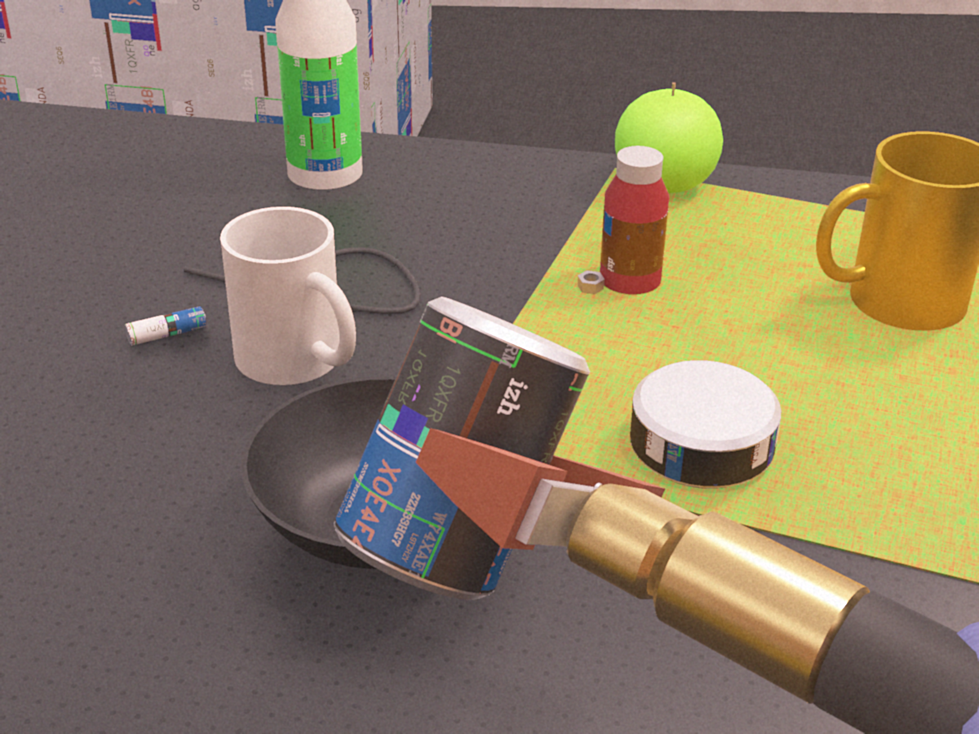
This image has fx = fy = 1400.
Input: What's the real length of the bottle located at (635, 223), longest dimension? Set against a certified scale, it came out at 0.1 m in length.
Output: 0.1 m
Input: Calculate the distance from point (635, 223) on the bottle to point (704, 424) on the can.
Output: ~0.192 m
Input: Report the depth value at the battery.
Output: ~0.904 m
